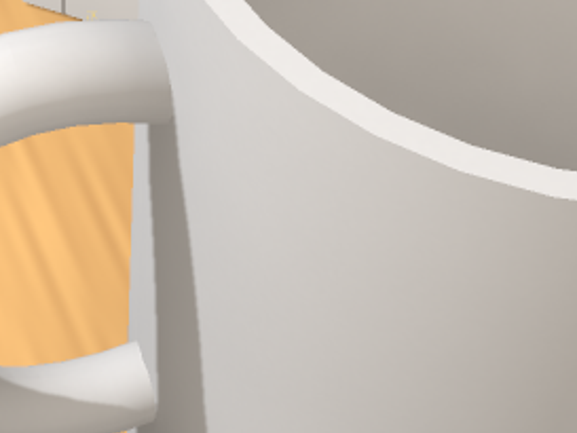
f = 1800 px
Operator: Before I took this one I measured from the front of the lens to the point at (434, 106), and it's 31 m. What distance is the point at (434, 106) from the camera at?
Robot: It looks closer to 0.256 m, so I'd double-check that 31 m.
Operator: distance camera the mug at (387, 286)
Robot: about 0.159 m
